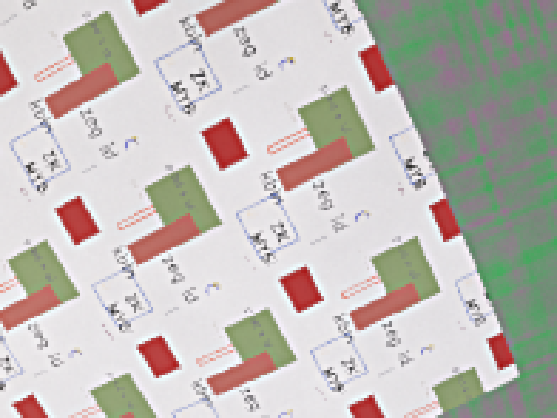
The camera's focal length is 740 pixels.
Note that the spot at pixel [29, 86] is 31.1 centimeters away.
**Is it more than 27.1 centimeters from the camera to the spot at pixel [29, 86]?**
Yes

